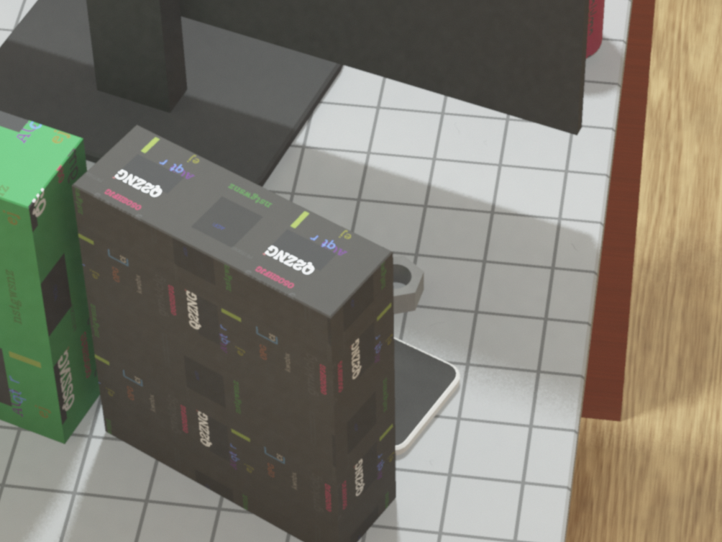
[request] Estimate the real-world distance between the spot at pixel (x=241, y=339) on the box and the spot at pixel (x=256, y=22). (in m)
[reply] 0.34 m
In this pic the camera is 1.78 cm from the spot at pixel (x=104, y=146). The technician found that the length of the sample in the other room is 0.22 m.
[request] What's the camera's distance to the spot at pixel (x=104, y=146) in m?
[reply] Roughly 1.78 m. The 1.78 cm figure must have the wrong number or unit.
